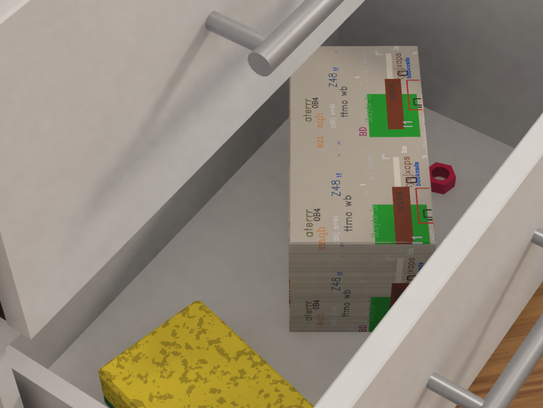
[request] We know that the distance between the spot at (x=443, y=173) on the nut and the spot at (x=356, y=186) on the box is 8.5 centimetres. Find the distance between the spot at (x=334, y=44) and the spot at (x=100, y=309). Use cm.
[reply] Approx. 16.6 centimetres
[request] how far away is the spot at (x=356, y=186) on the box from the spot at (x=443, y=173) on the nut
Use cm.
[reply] 8.5 centimetres
